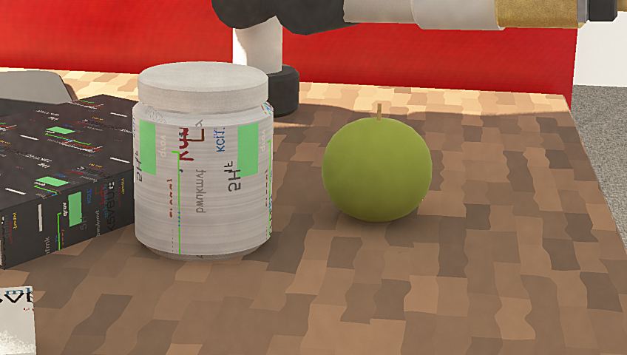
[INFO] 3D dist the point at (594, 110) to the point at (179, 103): 4187 mm
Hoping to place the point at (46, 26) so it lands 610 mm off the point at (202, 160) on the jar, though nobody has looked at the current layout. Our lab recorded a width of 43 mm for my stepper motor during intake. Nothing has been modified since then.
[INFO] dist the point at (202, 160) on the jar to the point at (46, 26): 572 mm
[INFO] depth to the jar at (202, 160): 614 mm
